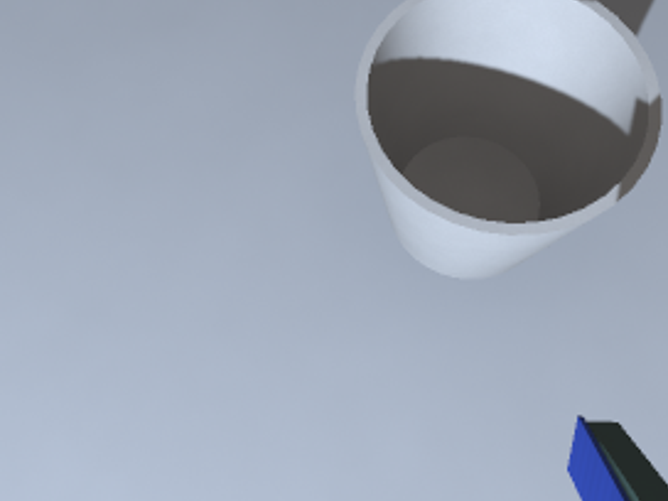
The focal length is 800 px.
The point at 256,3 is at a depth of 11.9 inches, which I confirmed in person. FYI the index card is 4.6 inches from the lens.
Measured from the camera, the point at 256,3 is 11.9 inches away.
